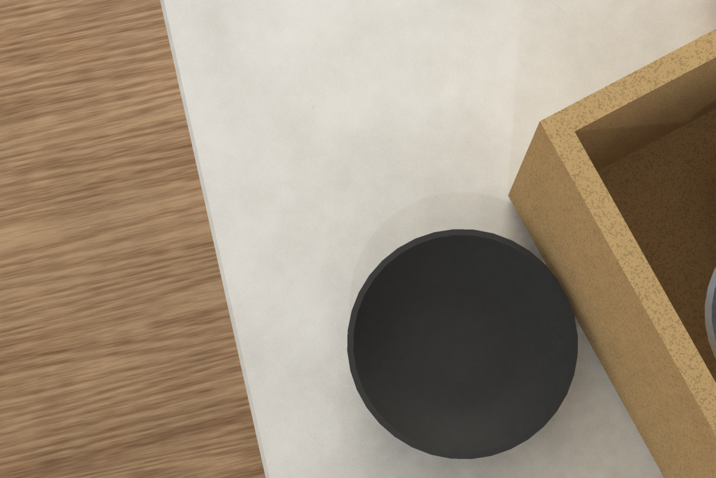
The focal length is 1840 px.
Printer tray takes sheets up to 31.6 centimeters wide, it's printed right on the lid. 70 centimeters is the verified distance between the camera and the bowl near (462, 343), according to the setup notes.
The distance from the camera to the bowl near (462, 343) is 70 centimeters.
